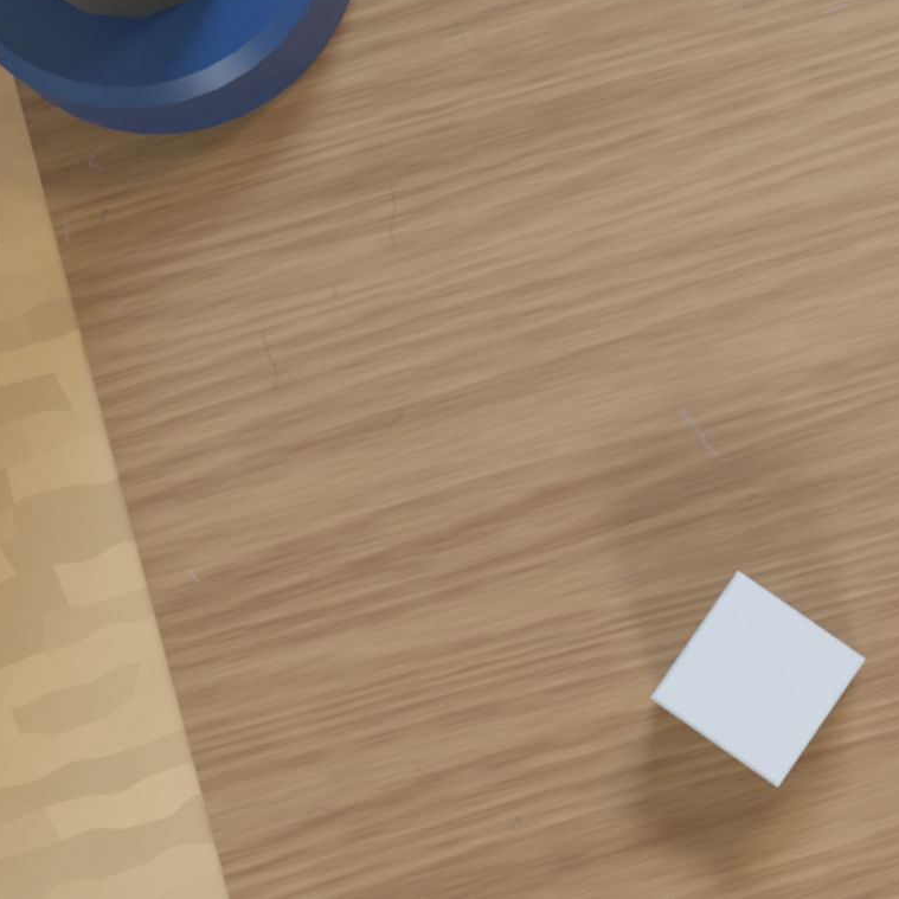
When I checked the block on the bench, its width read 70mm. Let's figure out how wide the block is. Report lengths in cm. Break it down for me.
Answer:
Real size = 7.0 cm (from the question)
No estimate is needed, so the answer is 7.0 cm.
